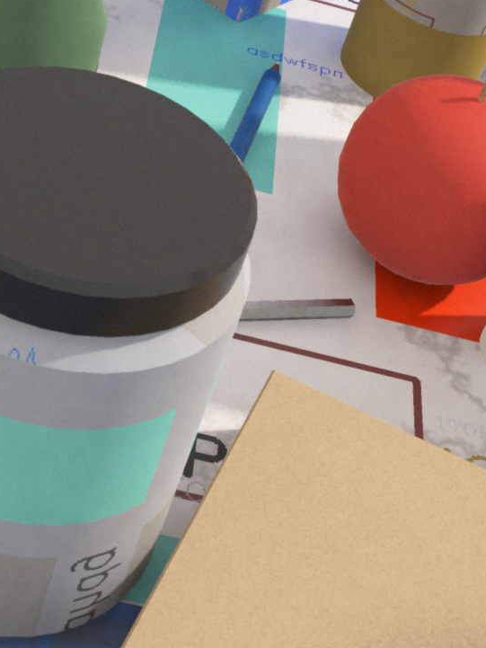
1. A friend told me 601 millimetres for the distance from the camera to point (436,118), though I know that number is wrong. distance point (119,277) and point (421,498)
Approx. 146 millimetres.
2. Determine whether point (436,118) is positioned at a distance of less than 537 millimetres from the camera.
Yes.
